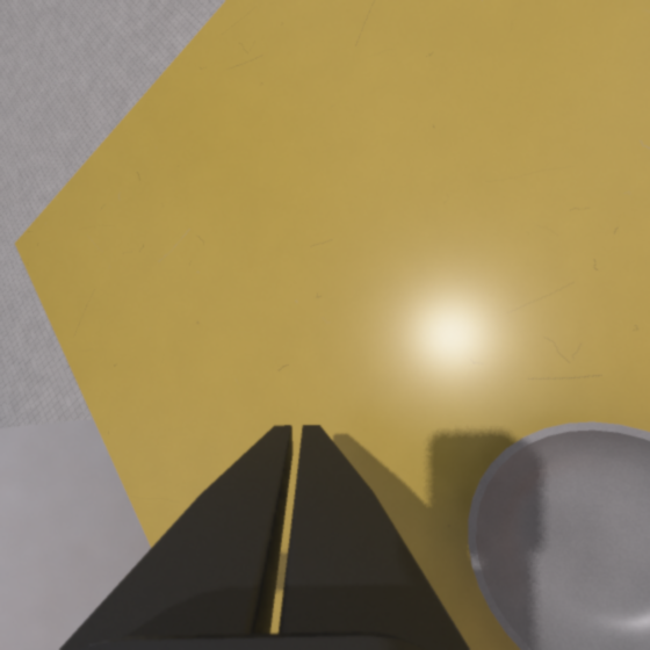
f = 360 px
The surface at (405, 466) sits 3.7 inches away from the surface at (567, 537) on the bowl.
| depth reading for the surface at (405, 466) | 9.5 inches |
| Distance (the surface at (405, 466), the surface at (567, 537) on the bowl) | 3.7 inches |
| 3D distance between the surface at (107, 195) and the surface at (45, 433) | 24.3 inches |
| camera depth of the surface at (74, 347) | 14.4 inches |
